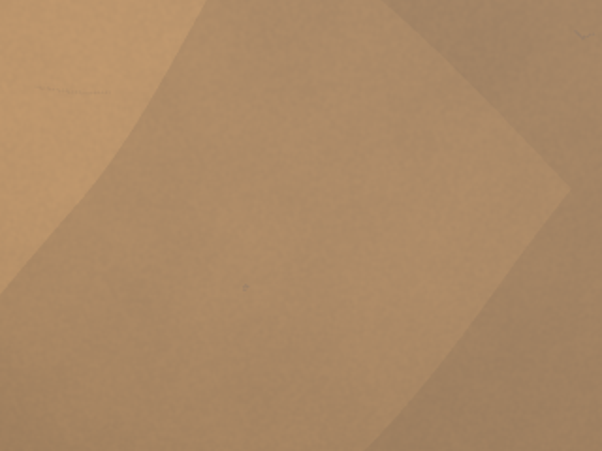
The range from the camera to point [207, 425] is 12.4 centimeters.
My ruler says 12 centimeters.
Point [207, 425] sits 12 centimeters from the camera.
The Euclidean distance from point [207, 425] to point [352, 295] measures 2.5 centimeters.
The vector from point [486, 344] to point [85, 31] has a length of 6.1 centimeters.
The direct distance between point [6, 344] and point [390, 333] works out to 4.7 centimeters.
